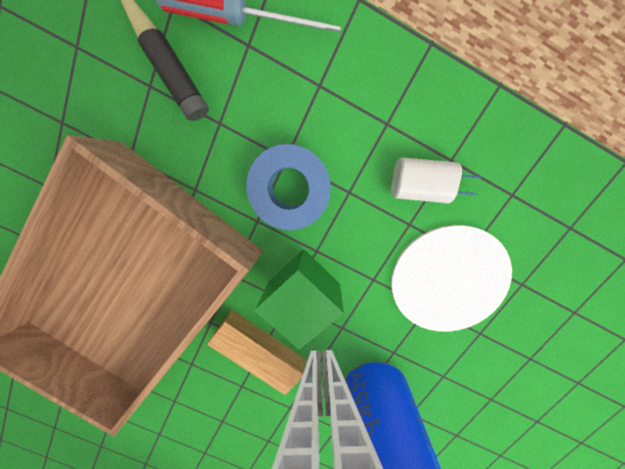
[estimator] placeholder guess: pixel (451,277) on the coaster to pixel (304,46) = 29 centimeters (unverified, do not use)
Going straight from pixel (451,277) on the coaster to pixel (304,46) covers 22 centimeters.
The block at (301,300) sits 17 centimeters from the camera.
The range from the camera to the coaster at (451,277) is 21 centimeters.
